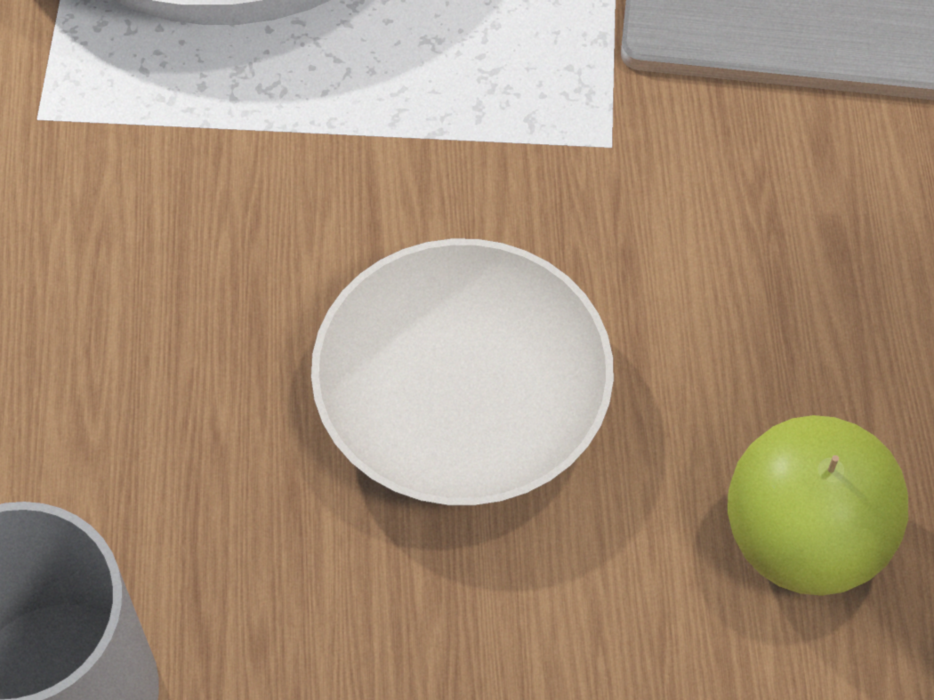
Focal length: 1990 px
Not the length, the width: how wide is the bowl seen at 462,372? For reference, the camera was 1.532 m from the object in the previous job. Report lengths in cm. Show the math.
Depth ~ 80.6 cm
Endpoints: (311, 372), (612, 372)
Size in the image = 612 - 311 = 301 px
Real size = depth * size in the image / focal length = 80.6 * 301 / 1990 = 12.2 cm
